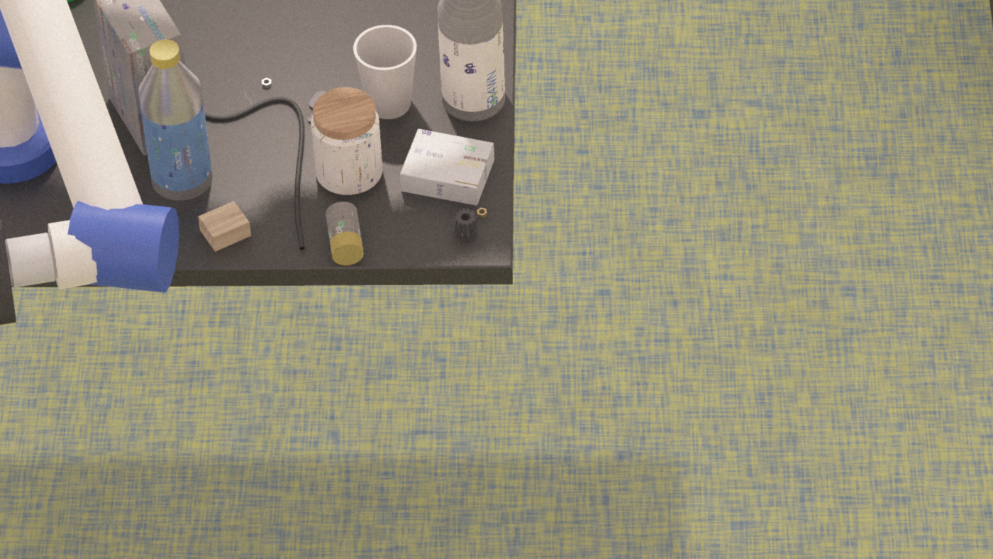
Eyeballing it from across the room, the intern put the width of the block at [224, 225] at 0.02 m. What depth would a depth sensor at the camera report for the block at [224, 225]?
Approximately 3.55 m.
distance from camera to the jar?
3.54 m or so.
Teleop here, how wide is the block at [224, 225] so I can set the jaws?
I'd say 0.05 m.
